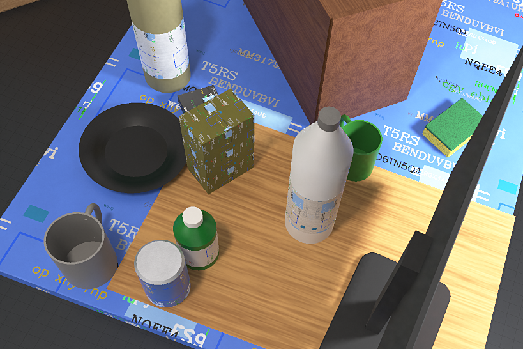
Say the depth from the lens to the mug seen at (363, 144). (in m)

1.15m

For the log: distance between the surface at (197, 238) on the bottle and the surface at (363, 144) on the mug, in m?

0.38m

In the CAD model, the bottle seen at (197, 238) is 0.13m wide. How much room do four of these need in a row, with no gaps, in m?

0.52m

